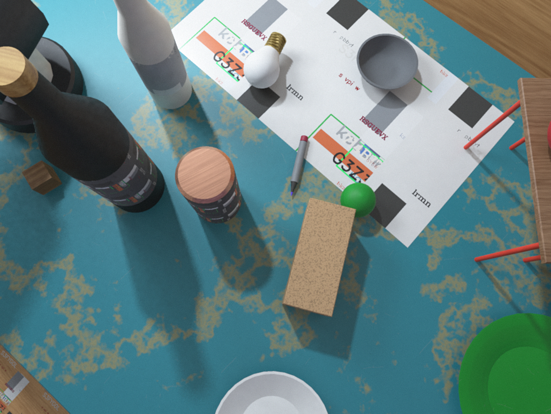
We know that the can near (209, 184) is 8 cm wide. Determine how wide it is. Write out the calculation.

Actual size ≈ 8.0 cm (as stated)
There's nothing to calculate: the width is 8.0 cm.
